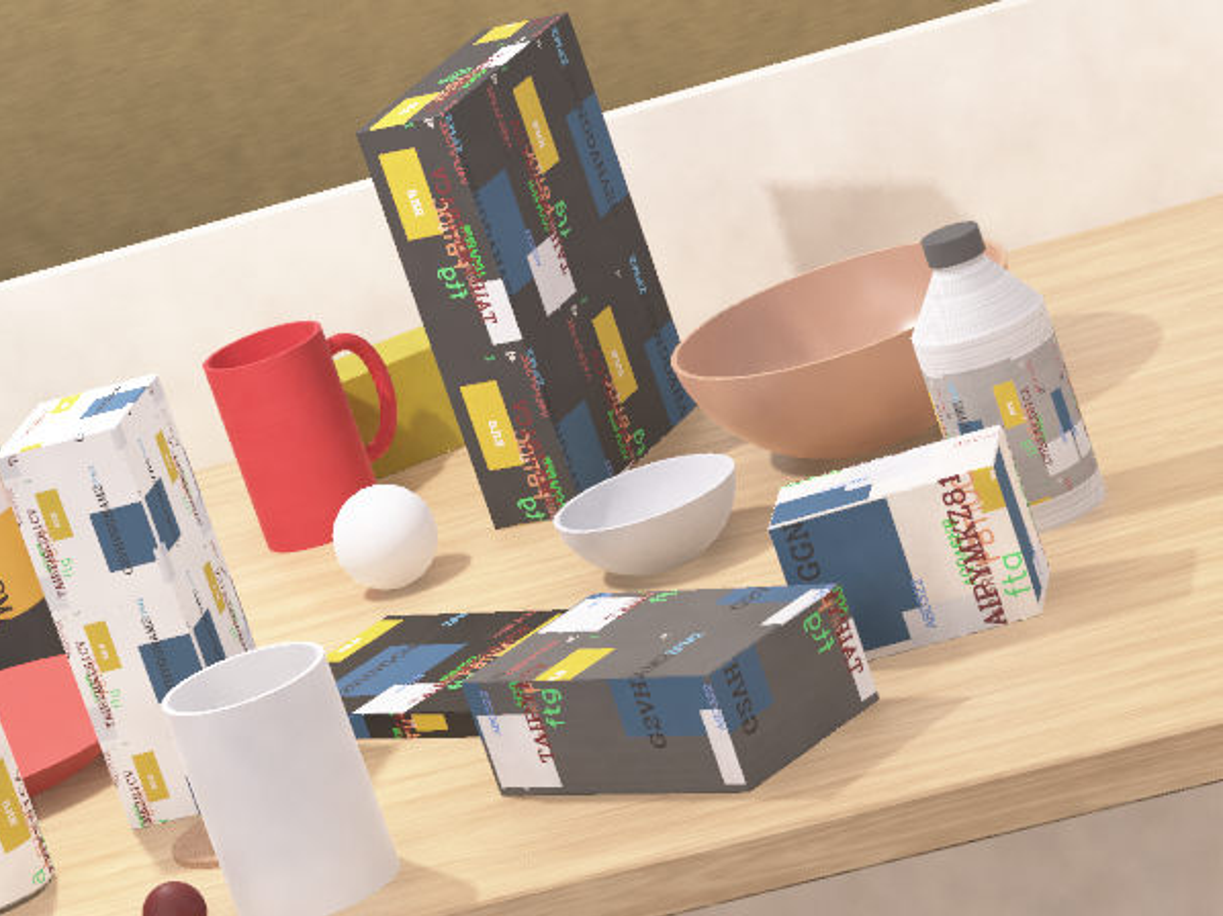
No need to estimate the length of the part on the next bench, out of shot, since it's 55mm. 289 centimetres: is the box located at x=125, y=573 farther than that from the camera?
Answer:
yes
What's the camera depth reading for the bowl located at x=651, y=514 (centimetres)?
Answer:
406 centimetres
